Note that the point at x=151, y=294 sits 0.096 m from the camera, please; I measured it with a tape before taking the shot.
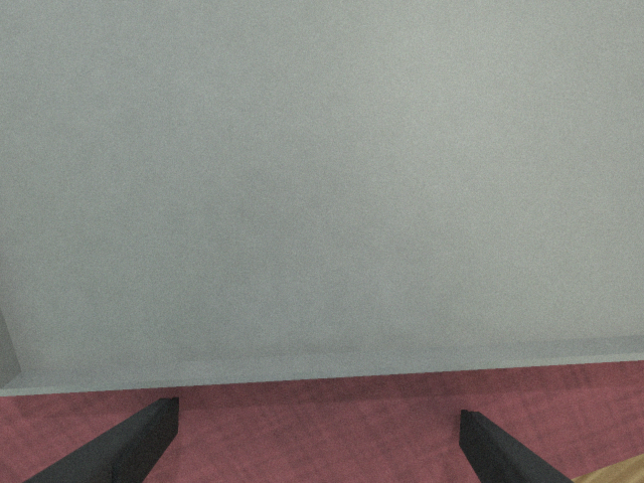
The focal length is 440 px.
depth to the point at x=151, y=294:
0.096 m
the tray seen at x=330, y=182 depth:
0.087 m
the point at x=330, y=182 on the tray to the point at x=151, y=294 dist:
0.046 m
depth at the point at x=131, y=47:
0.081 m
